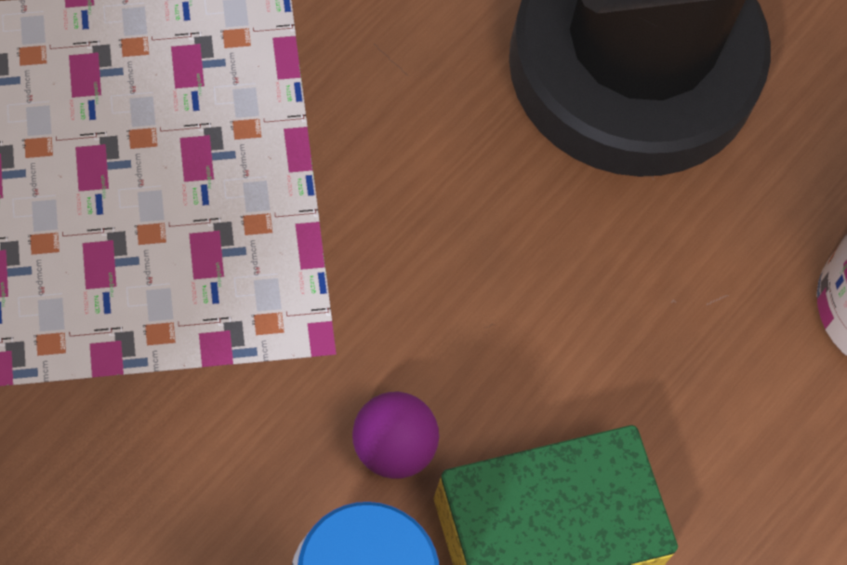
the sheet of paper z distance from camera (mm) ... 968
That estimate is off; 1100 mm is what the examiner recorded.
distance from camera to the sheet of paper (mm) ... 1100
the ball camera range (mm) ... 998
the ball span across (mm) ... 44
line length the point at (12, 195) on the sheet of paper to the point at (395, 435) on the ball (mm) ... 262
